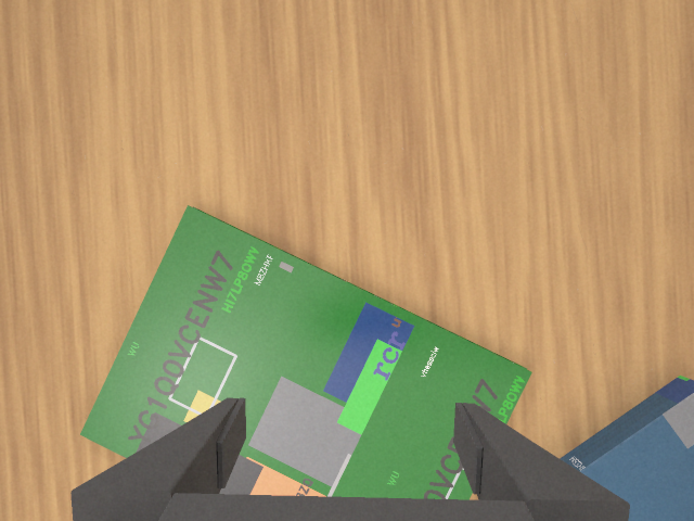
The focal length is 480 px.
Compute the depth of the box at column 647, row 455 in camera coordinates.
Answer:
I'd estimate 11.2 in.
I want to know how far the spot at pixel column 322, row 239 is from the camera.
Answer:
It's about 12.5 in away.
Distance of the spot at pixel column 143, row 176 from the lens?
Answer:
12.7 in or so.
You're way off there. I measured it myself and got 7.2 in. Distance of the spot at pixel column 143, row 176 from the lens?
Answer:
7.2 in from the camera.
